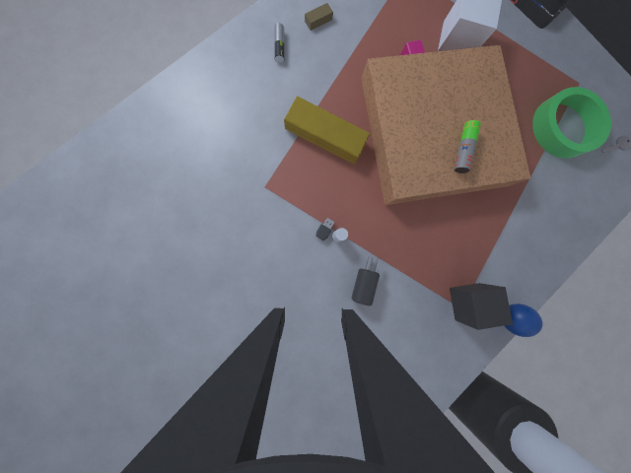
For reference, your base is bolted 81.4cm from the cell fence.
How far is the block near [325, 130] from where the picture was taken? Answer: 31.9cm.
